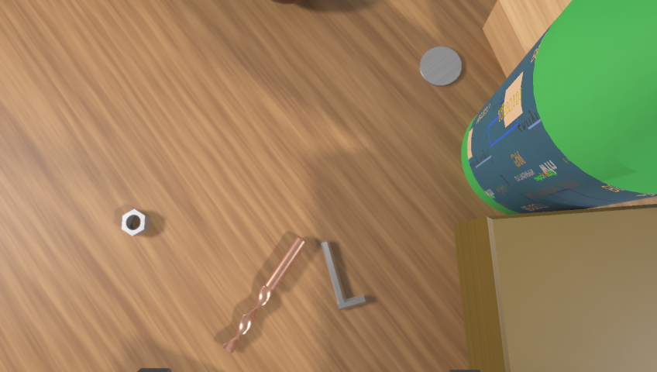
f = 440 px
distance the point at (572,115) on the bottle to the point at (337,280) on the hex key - 14.6 cm
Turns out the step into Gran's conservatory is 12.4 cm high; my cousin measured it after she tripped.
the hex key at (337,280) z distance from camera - 23.1 cm
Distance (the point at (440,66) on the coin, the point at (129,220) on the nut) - 19.4 cm
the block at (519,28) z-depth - 21.2 cm
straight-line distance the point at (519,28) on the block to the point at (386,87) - 7.2 cm
